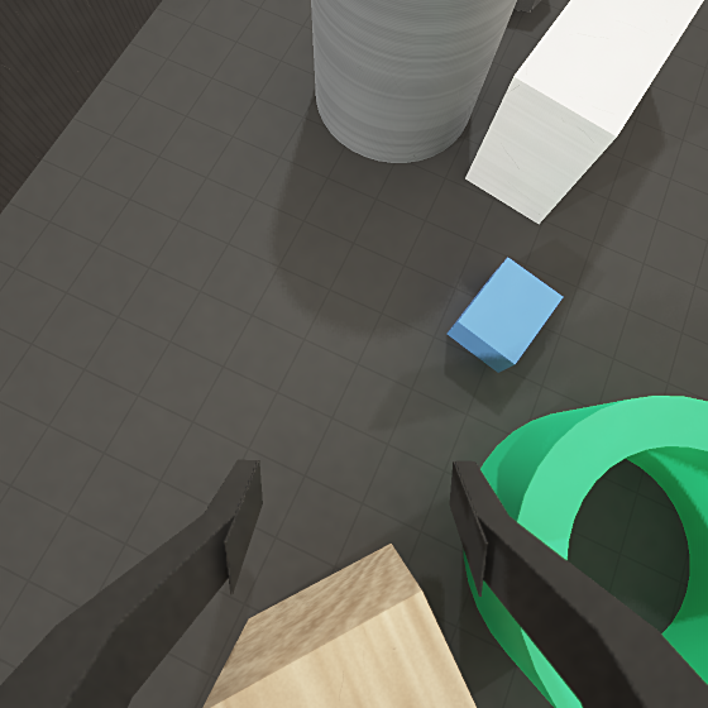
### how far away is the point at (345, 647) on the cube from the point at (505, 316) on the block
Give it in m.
about 0.126 m

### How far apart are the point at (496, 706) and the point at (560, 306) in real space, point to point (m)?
about 0.159 m

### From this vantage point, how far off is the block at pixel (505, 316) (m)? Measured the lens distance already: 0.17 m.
0.17 m

